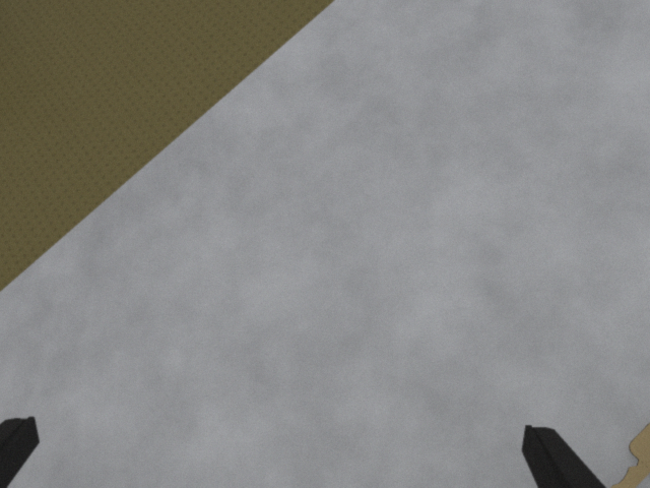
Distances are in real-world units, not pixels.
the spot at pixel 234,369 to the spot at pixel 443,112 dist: 23.3 cm
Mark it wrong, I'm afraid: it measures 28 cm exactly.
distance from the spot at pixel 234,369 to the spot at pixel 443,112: 28 cm
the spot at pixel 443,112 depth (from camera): 49.5 cm
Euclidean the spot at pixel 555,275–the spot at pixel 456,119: 15.6 cm
